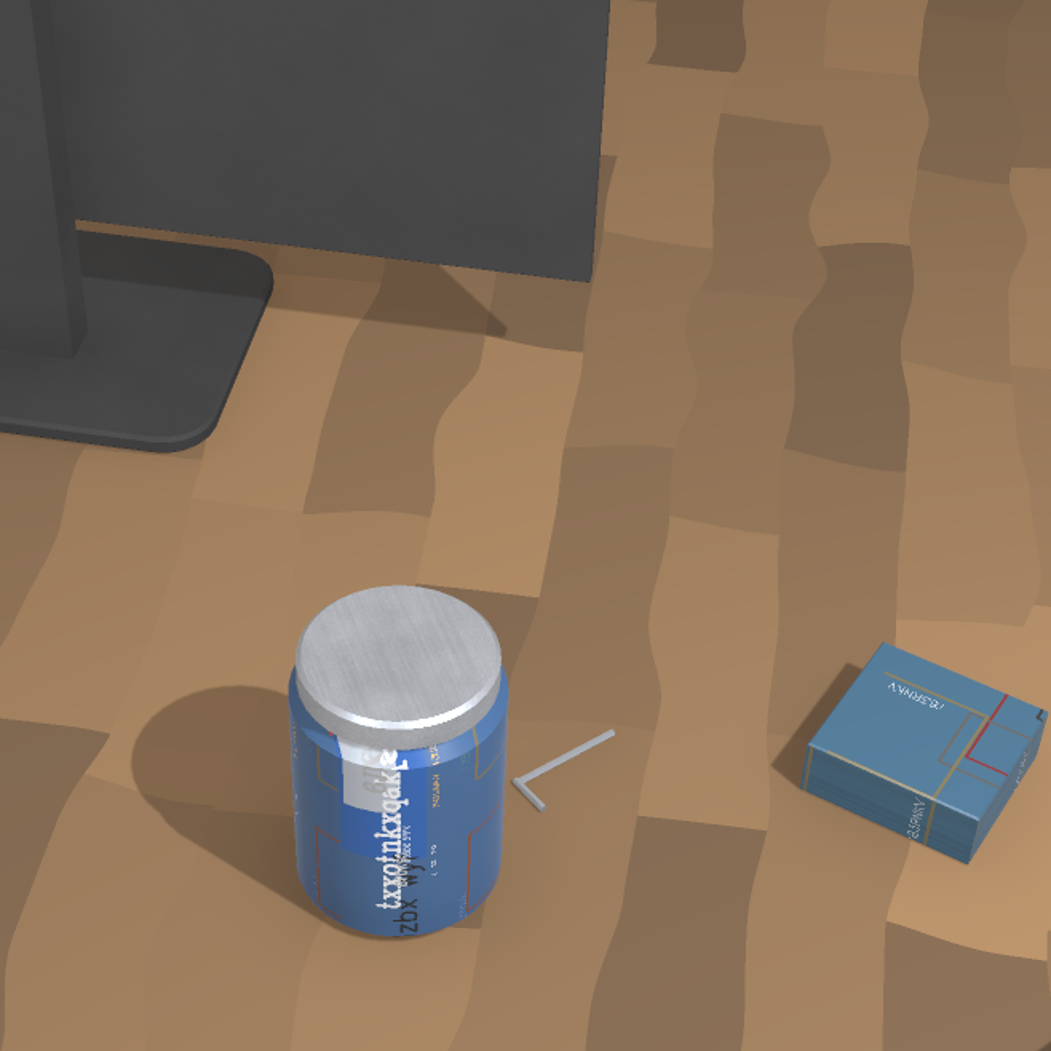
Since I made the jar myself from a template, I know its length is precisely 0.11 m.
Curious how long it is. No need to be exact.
0.11 m

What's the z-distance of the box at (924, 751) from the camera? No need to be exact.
0.77 m

